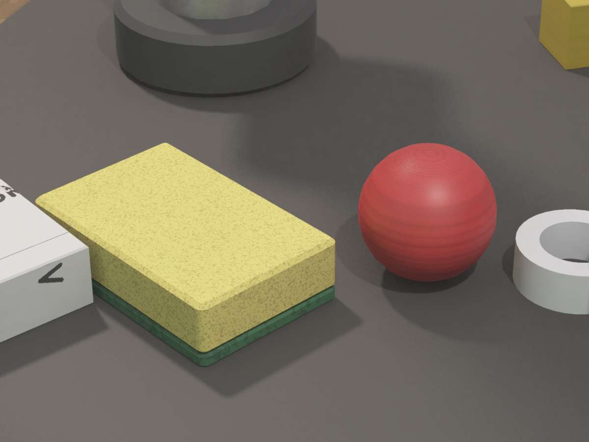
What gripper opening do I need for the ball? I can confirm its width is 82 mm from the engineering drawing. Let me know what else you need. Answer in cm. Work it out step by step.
True size ~ 8.2 cm (given)
Answer: 8.2 cm
